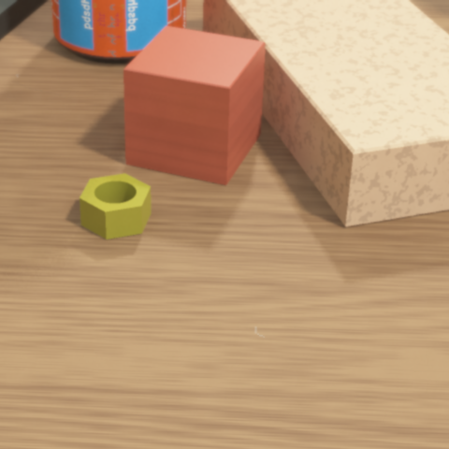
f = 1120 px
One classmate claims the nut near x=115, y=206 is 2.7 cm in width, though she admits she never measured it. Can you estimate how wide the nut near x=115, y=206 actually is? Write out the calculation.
Depth ≈ 33.6 cm
Opposite edges: (81, 208), (150, 204)
Apparent size = √((150 − 81)² + (208 − 204)²) = 69 px
True size = depth × apparent size / focal length = 33.6 × 69 / 1120 = 2.1 cm
